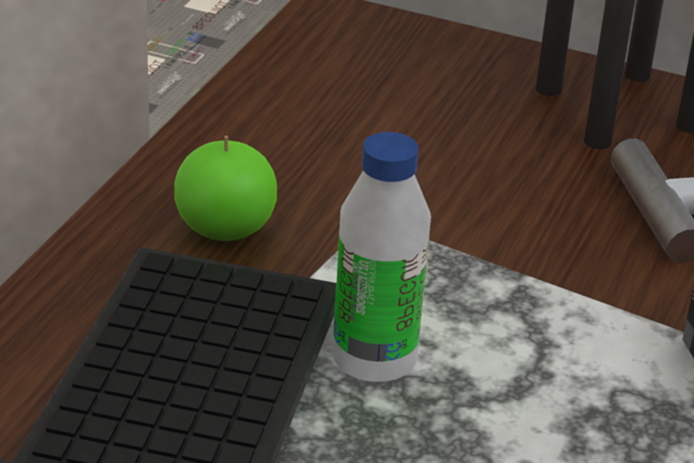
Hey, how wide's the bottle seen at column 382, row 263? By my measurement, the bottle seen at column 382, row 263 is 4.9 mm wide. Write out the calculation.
4.9 mm can't be right, so I'll go by the picture.
Distance ≈ 91.6 cm
Endpoints: (338, 253), (425, 260)
Span in the image = √((425 - 338)² + (260 - 253)²) = 87 px
Focal length ≈ 1650 px
Physical span = distance × span in the image / focal length = 91.6 × 87 / 1650 = 4.8 cm
